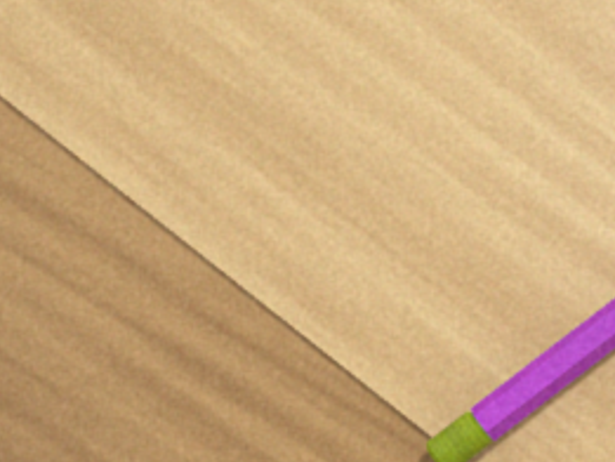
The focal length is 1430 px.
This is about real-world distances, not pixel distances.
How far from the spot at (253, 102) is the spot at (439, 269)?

Approximately 60mm.

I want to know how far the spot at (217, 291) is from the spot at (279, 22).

Approximately 66mm.

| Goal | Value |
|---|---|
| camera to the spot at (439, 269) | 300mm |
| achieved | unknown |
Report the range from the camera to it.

Approximately 329mm.

